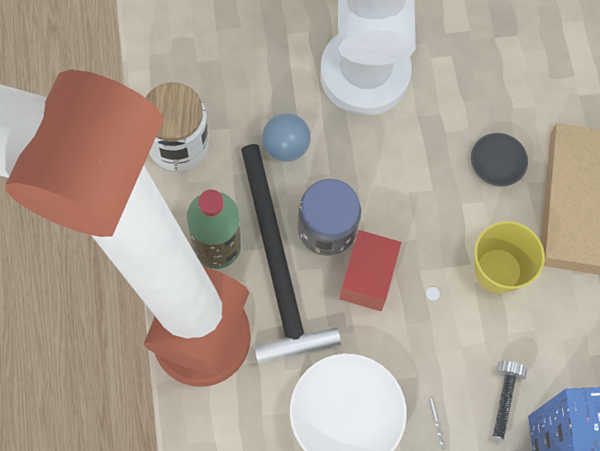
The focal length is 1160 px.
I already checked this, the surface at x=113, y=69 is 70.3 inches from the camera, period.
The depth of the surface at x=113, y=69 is 70.3 inches.
